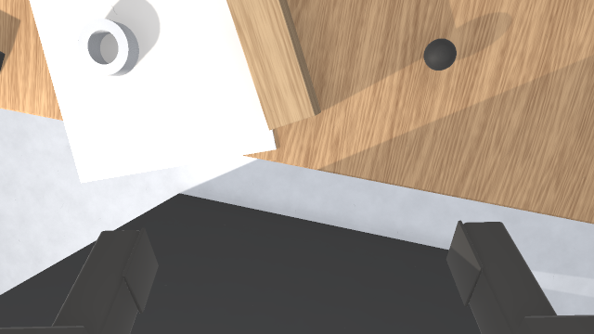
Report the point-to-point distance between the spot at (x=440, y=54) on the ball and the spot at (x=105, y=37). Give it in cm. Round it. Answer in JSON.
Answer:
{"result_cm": 32}
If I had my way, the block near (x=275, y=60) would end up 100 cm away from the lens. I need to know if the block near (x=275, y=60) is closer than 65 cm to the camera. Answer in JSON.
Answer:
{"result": true}
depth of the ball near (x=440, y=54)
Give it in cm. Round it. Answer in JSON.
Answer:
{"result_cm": 33}
